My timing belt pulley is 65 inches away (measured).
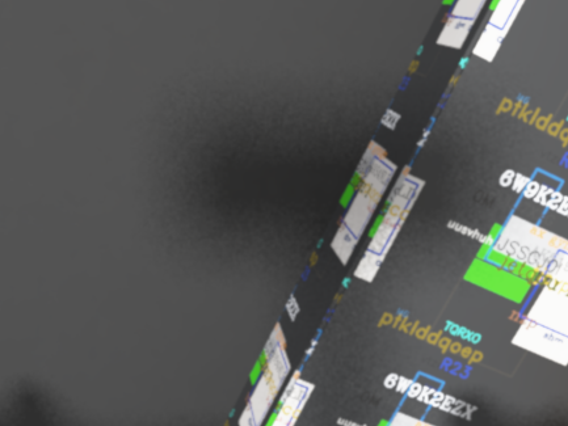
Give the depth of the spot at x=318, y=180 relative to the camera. 8.3 inches.
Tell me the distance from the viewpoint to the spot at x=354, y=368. 7.6 inches.
